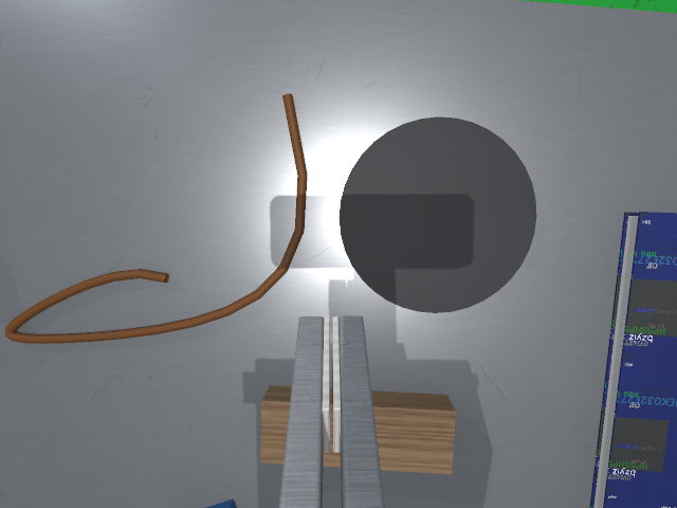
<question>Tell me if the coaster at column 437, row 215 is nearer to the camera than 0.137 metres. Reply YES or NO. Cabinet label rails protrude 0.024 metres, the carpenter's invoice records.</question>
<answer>NO</answer>
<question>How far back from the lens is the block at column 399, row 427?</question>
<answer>0.182 metres</answer>
